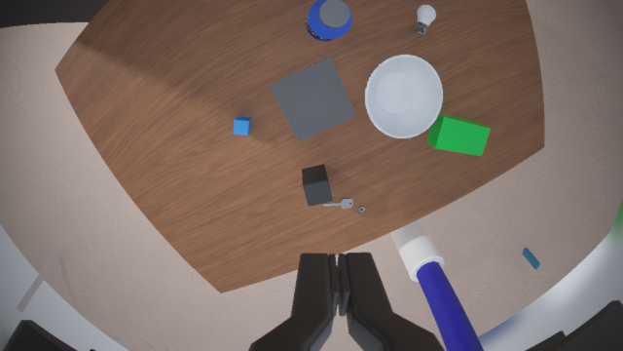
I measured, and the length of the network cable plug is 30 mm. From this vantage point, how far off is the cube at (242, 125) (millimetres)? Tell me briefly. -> The camera depth at the cube at (242, 125) is 340 mm.
